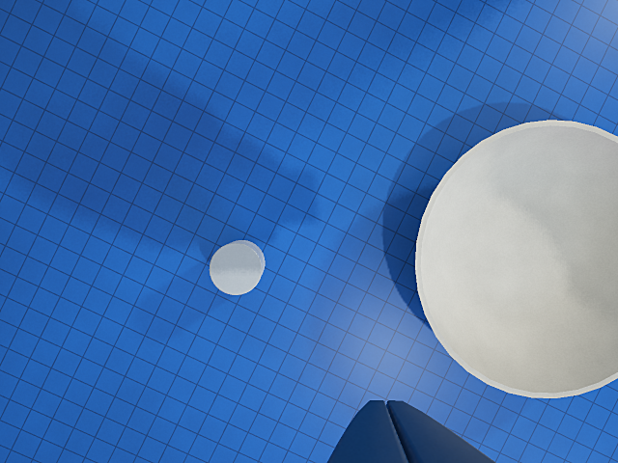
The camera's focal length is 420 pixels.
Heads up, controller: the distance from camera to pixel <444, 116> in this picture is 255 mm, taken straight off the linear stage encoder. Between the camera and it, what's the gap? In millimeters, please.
255
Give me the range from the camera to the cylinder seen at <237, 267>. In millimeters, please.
221
